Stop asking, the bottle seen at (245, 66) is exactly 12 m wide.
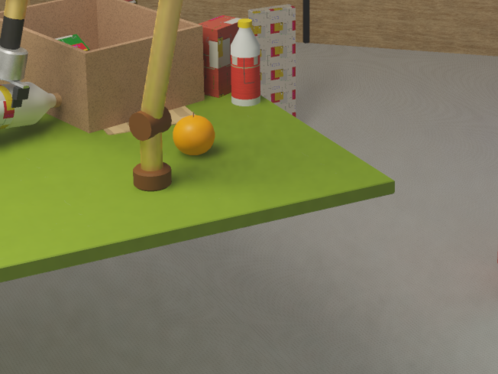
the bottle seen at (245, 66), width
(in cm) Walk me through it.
12 m can't be right, so I'll go by the picture.
Distance ≈ 271.9 cm
Edges: (231, 62), (260, 62)
Apparent size = 260 - 231 = 29 px
Focal length ≈ 1260 px
Real size = distance × apparent size / focal length = 271.9 × 29 / 1260 = 6.3 cm
